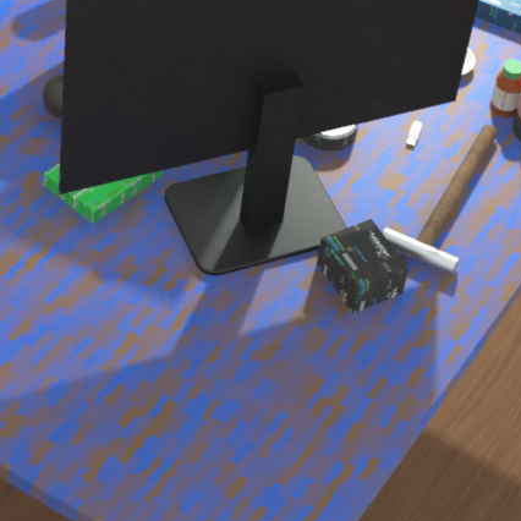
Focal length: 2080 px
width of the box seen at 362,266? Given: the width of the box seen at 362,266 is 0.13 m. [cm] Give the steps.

Physical size = 13.0 cm (from the question)
Answer: 13.0 cm
